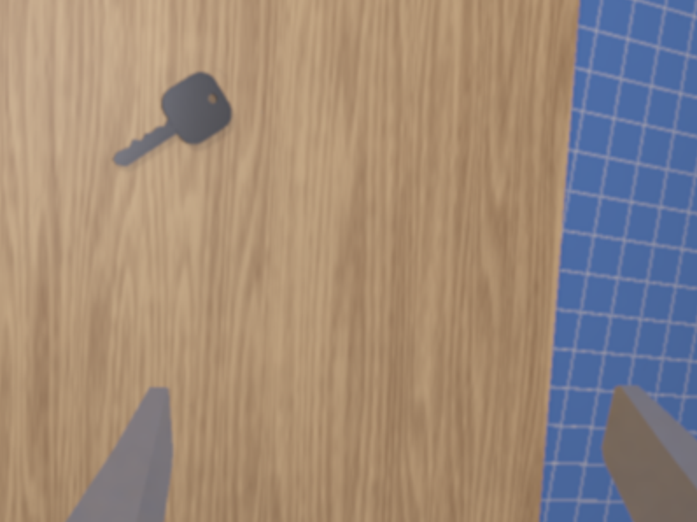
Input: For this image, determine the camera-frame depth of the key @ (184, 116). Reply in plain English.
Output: The depth of the key @ (184, 116) is 35.7 cm.
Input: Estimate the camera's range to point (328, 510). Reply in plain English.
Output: Point (328, 510) is at a depth of 41.4 cm.
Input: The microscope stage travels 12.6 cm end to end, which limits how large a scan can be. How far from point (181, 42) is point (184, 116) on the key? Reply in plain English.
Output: Measured point to point, point (184, 116) on the key and point (181, 42) are 3.2 cm apart.
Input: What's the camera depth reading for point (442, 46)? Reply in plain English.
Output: The distance from the camera to point (442, 46) is 41 cm.
